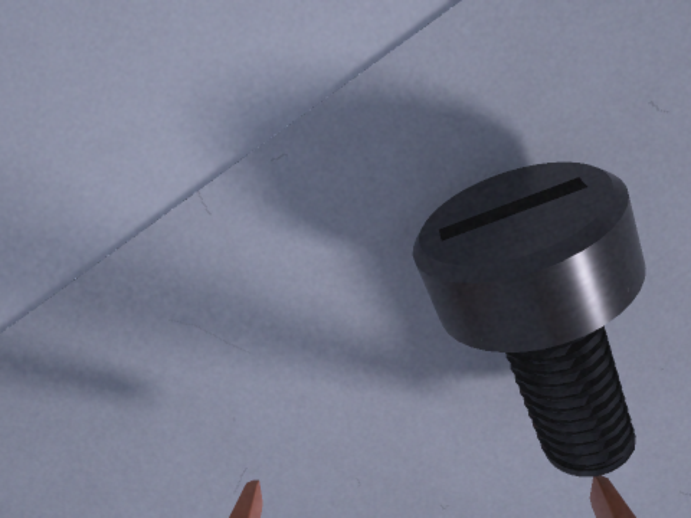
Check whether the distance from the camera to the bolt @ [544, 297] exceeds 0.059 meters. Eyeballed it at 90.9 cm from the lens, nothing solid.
yes
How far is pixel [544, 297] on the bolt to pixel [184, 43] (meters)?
0.079 meters
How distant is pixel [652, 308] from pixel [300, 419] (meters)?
0.089 meters
